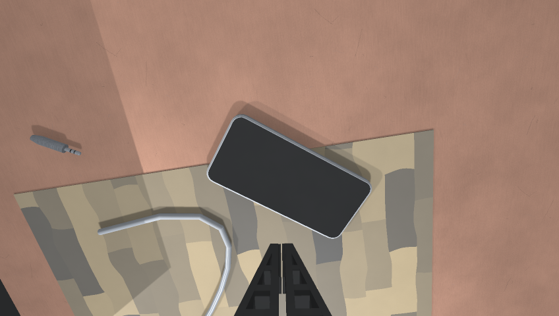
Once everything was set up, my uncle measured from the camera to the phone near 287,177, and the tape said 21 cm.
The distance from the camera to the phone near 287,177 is 21 cm.
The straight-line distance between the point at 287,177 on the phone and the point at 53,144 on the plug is 17 cm.
